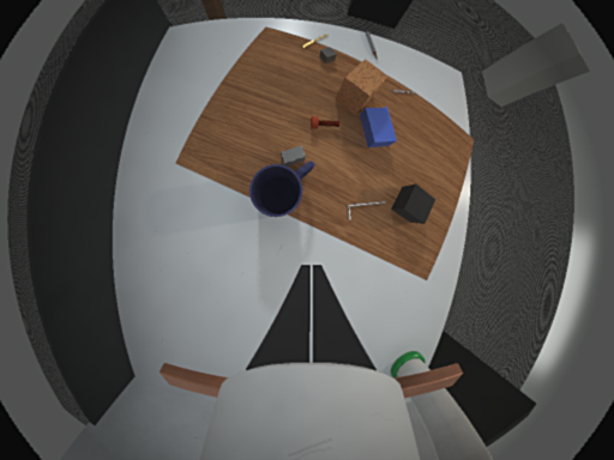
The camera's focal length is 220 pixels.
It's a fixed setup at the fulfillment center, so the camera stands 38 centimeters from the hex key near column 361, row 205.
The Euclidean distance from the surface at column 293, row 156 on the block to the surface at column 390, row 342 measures 43 centimeters.
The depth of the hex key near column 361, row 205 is 38 centimeters.
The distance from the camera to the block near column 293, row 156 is 33 centimeters.
